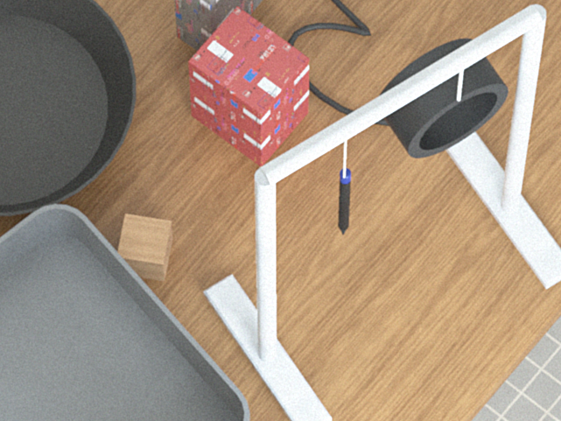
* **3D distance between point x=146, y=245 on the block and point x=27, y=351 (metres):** 0.14
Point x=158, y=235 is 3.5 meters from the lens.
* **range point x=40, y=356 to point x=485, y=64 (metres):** 0.51
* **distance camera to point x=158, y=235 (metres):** 3.5
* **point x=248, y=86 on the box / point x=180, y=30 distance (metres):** 0.15
